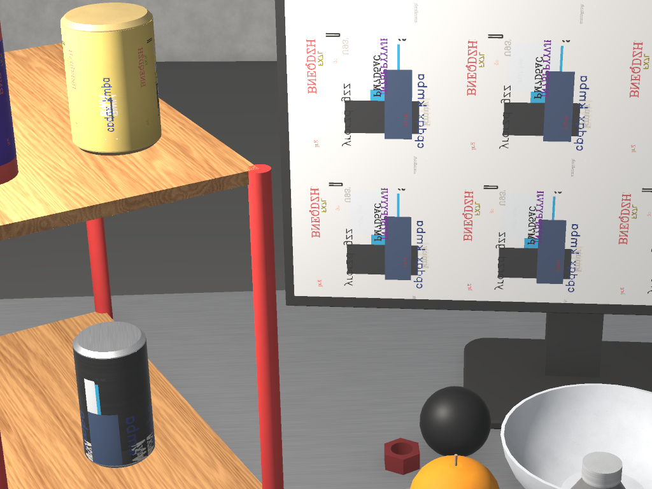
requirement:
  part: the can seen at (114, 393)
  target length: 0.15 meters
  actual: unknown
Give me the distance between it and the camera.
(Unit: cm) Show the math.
Actual size ≈ 13.4 cm
Endpoints: (107, 321), (121, 466)
Size in pixels = sqrt((121 - 107)^2 + (466 - 321)^2) = 146 px
Focal length ≈ 1400 px
Distance = focal length * actual size / size in pixels = 1400 * 13.4 / 146 = 128.5 cm
